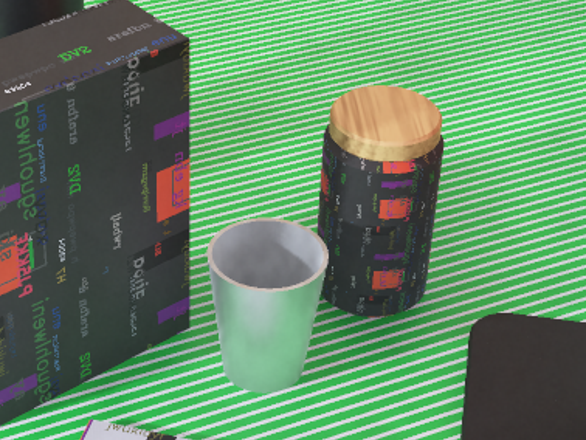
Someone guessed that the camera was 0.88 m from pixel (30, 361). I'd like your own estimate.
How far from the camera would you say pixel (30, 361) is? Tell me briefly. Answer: Along the camera's viewing axis, pixel (30, 361) is 0.877 m out.
